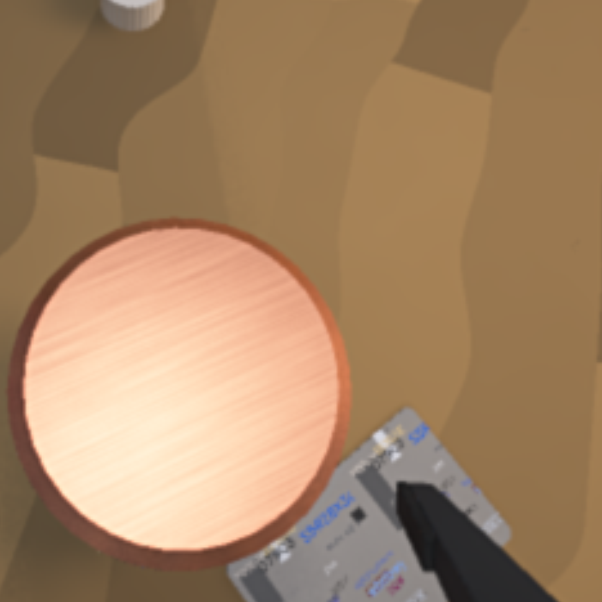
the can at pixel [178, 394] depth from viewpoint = 16 centimetres
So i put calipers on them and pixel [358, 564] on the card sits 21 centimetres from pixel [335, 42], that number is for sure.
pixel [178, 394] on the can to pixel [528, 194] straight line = 22 centimetres
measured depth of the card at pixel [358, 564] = 27 centimetres
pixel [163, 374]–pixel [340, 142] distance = 18 centimetres
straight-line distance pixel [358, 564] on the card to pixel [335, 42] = 21 centimetres
